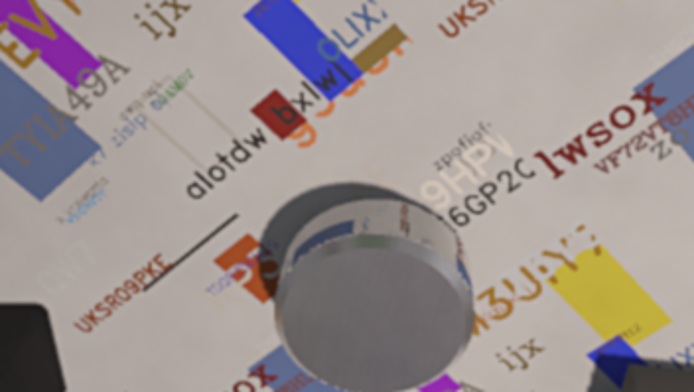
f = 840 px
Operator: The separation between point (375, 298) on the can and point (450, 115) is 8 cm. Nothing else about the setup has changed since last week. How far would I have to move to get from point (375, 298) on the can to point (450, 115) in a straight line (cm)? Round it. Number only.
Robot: 8
